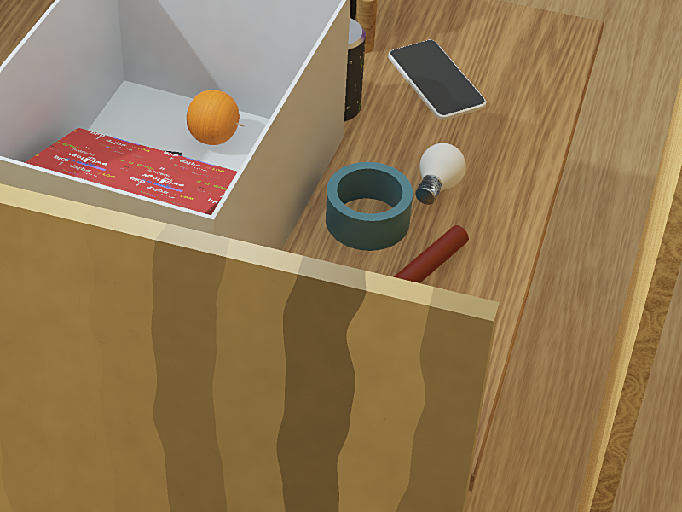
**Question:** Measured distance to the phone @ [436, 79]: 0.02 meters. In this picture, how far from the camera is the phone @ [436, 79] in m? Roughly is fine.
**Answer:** I think there's been a mix-up: it looks like 2 meters, not 0.02 meters.

